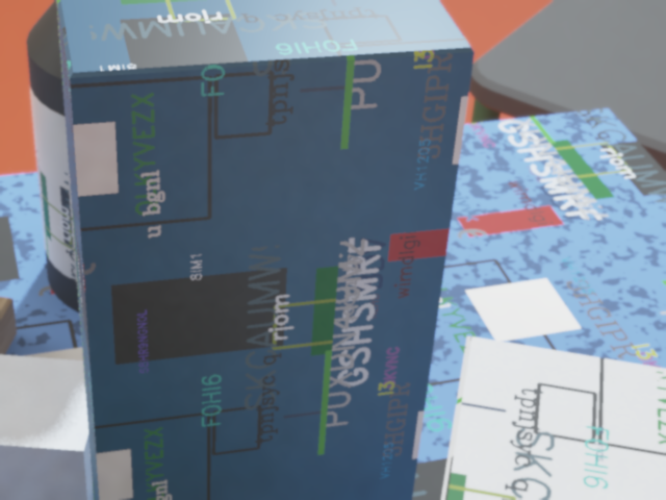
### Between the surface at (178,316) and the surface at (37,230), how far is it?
0.233 metres

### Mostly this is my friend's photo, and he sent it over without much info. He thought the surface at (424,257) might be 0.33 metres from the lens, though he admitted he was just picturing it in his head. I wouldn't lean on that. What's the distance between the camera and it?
0.31 metres

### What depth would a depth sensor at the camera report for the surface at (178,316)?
0.302 metres

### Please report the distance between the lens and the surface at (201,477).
0.336 metres

